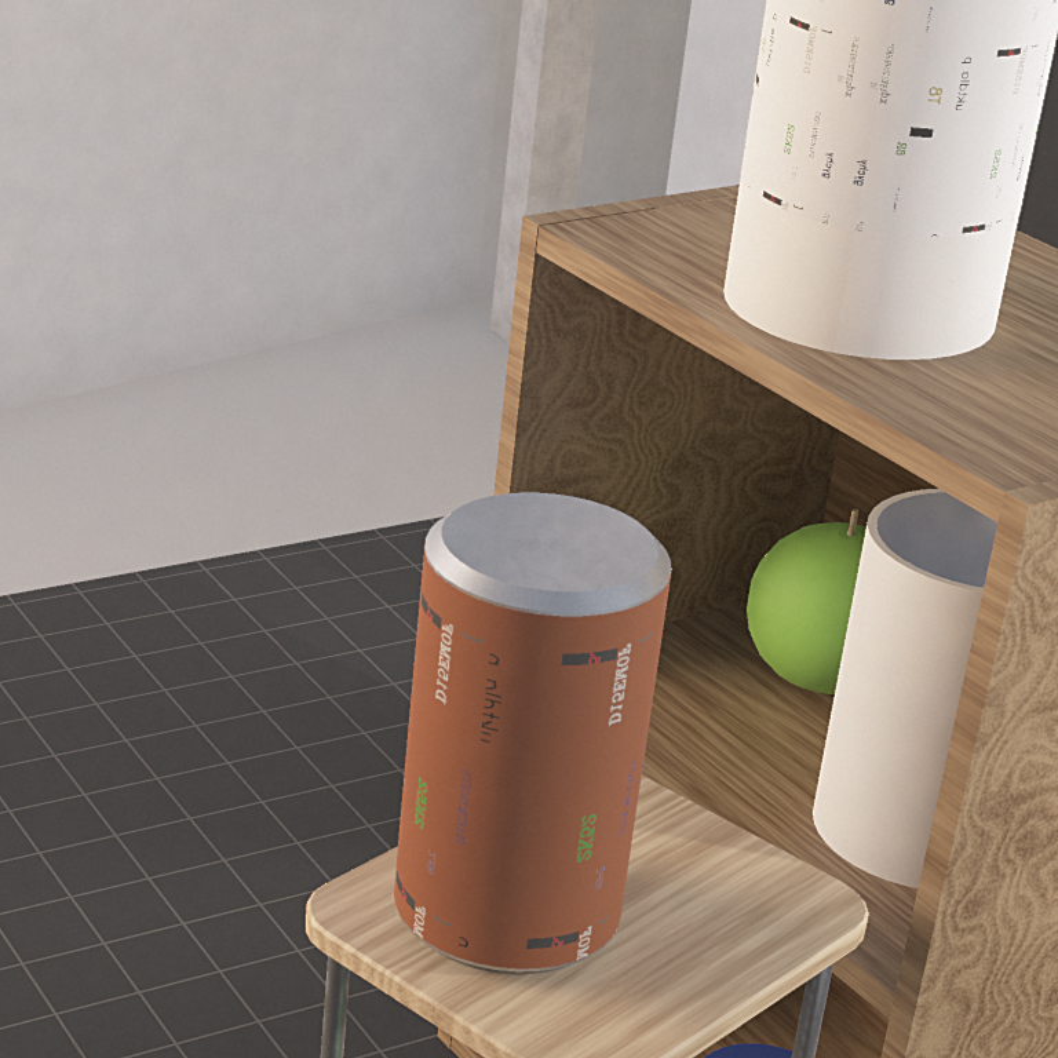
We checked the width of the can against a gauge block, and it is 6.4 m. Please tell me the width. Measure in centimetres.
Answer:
6.4 m can't be right. It looks like about 6.4 cm.
